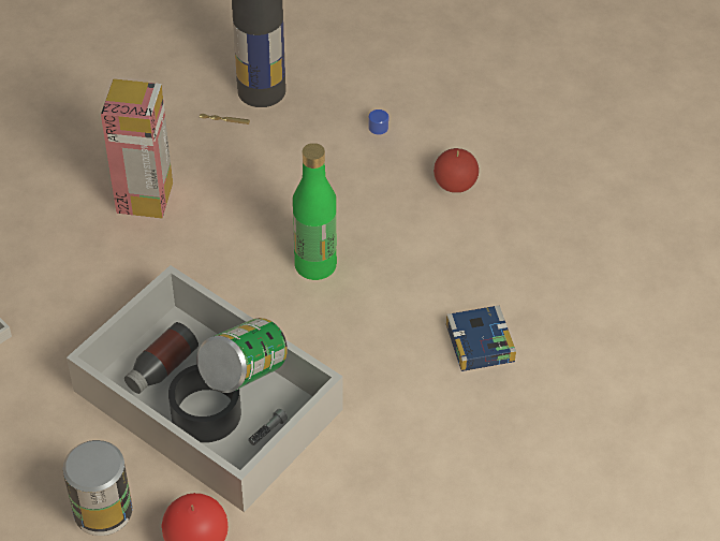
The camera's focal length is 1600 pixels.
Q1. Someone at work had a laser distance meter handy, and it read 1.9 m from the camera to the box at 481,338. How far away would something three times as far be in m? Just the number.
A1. 5.7

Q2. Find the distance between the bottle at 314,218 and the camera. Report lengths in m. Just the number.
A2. 1.9

